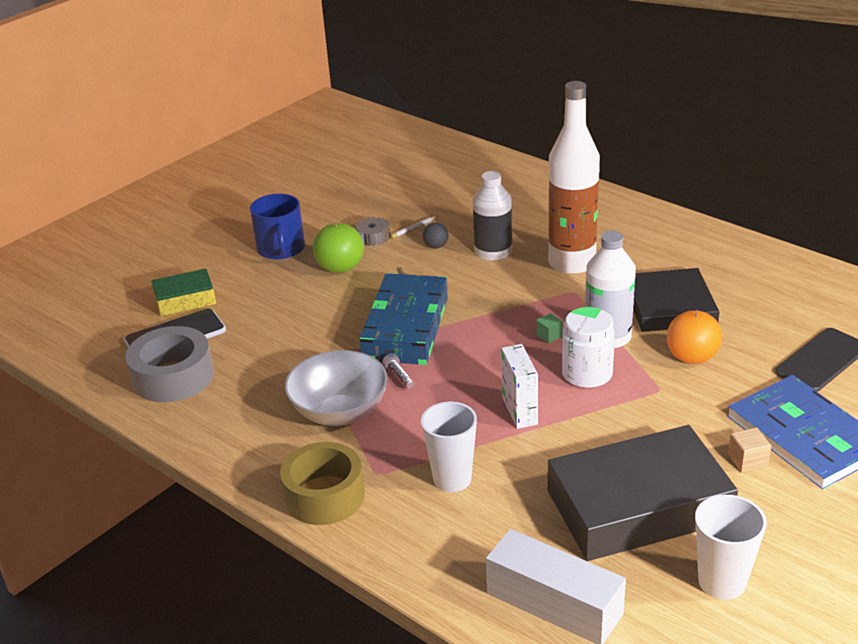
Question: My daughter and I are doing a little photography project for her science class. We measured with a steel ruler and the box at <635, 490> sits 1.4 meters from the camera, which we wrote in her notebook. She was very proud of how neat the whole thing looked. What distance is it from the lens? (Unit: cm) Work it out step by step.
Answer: Depth = 140.0 cm (given)
No estimate is needed, so the answer is 140.0 cm.
